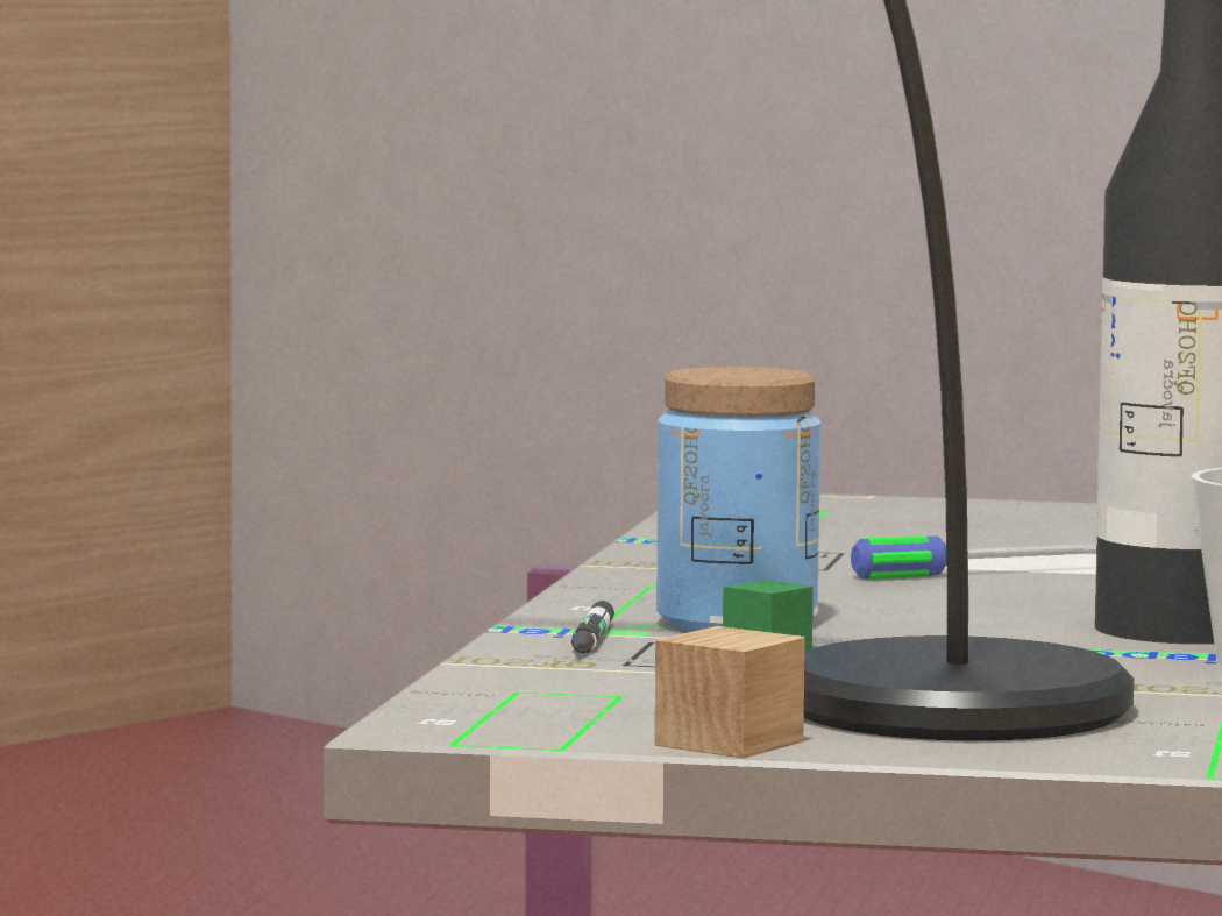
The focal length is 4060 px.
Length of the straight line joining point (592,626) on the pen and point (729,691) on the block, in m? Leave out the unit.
0.23
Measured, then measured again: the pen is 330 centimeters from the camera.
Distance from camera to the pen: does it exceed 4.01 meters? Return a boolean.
false
